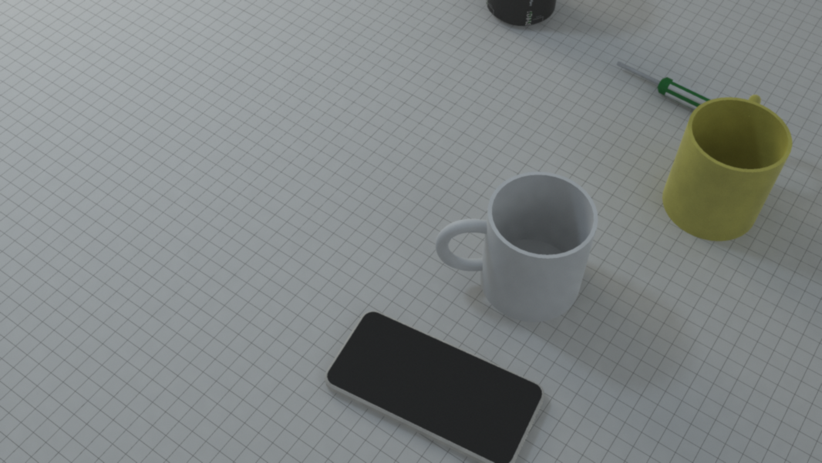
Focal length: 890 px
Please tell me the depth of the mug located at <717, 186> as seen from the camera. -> 27 in
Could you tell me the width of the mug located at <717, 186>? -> 3 in
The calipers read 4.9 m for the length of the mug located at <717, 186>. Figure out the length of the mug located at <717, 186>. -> Roughly 4.9 in. The 4.9 m figure must have the wrong number or unit.
